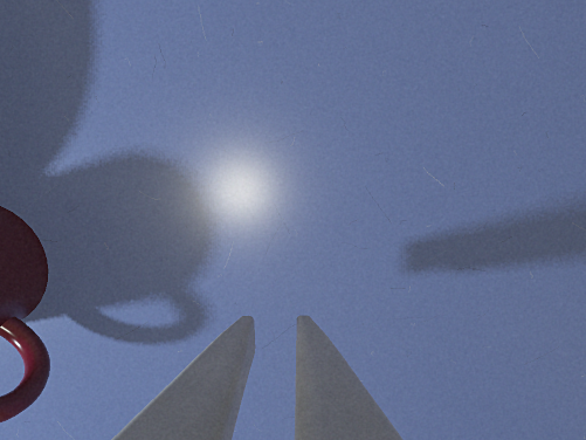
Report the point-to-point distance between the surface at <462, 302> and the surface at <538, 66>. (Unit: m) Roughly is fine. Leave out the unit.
0.13
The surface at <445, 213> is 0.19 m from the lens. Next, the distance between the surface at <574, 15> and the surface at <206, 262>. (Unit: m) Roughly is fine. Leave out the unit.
0.23
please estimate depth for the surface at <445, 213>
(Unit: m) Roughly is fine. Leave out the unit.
0.19
